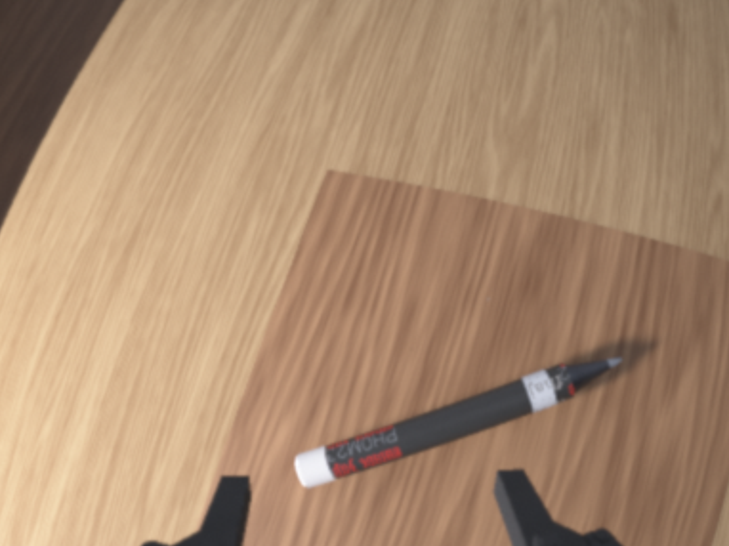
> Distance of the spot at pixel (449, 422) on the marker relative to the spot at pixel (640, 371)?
Measured point to point, the spot at pixel (449, 422) on the marker and the spot at pixel (640, 371) are 88 mm apart.
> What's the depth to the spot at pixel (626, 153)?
In camera coordinates, the spot at pixel (626, 153) has a depth of 267 mm.
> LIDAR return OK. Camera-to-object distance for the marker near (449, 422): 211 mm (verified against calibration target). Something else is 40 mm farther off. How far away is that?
That would be 251 mm.
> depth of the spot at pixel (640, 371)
Seen from the camera, the spot at pixel (640, 371) lies at a depth of 215 mm.
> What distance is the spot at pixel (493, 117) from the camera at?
The spot at pixel (493, 117) is at a depth of 273 mm.
